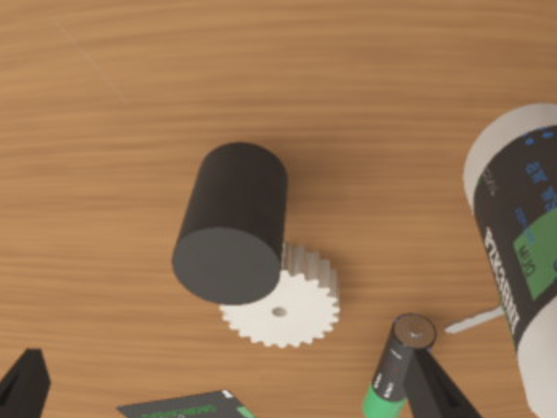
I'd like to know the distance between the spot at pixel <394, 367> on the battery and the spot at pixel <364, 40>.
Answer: About 15 centimeters, straight-line.
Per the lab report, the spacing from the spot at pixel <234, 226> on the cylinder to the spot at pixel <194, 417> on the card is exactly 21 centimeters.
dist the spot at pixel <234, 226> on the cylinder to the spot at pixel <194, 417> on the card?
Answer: From what you told me, 21 centimeters.
